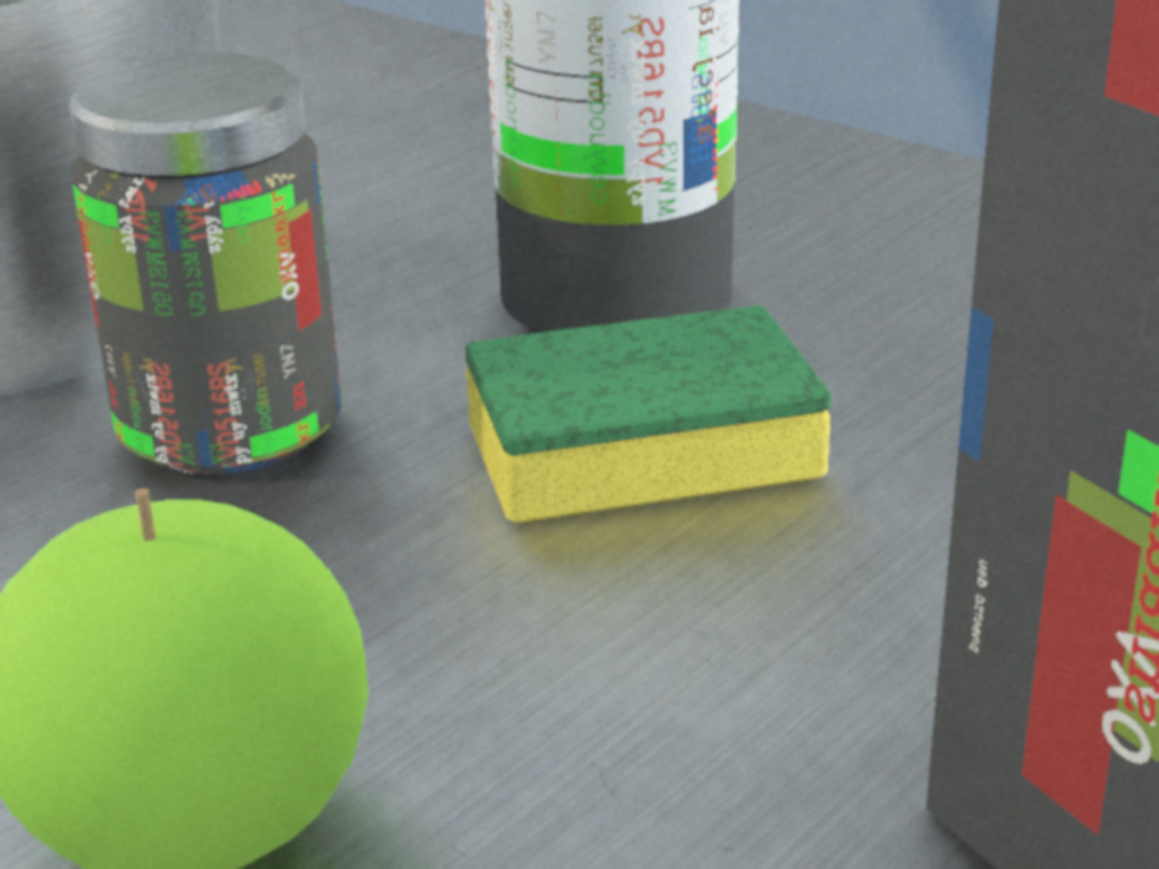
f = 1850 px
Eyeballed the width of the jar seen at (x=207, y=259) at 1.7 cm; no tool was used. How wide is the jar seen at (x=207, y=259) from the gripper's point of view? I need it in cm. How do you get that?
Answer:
Depth ≈ 49.2 cm
Endpoints: (88, 282), (324, 243)
Apparent size = √((324 - 88)² + (282 - 243)²) = 239 px
True size = depth · apparent size / focal length = 49.2 · 239 / 1850 = 6.4 cm
